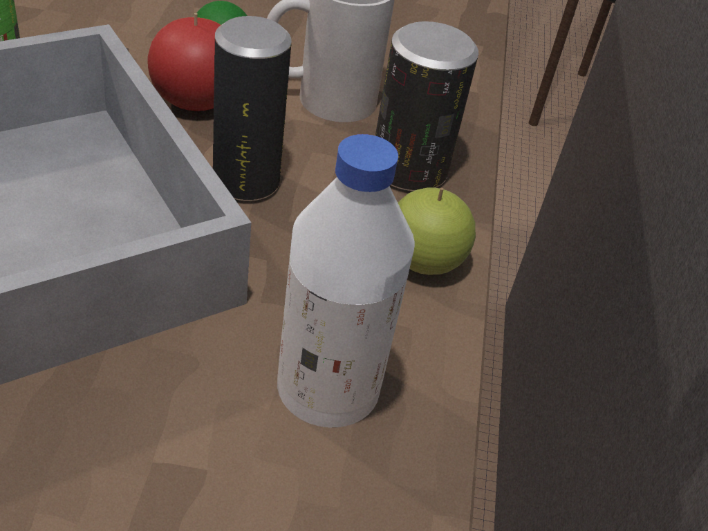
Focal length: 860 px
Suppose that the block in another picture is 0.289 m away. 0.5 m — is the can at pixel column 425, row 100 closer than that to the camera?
No.
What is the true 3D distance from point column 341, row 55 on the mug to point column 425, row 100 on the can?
Around 0.114 m, point to point.
